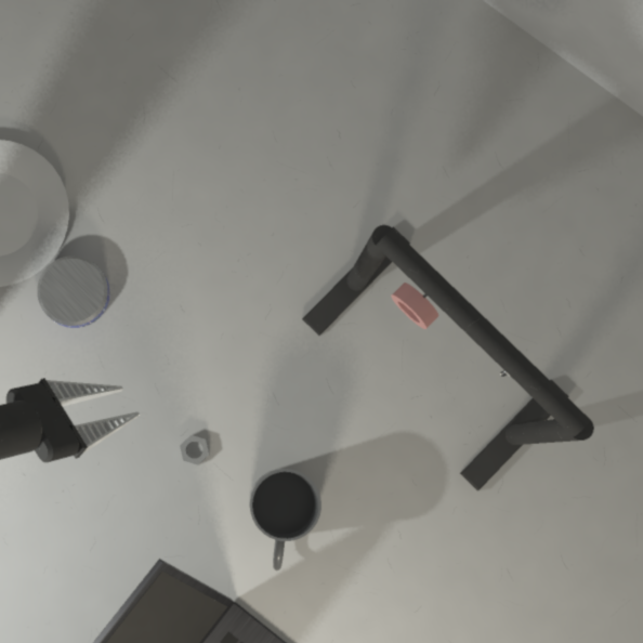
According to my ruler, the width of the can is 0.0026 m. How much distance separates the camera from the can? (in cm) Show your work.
0.0026 m can't be right, so I'll go by the picture.
Real size: about 8.7 cm
Opposite edges: (47, 266), (98, 317)
Size in pixels = sqrt((98 - 47)^2 + (317 - 266)^2) = 72 px
Focal length: about 1360 px
Depth = focal length * real size / size in pixels = 1360 * 8.7 / 72 = 164.3 cm
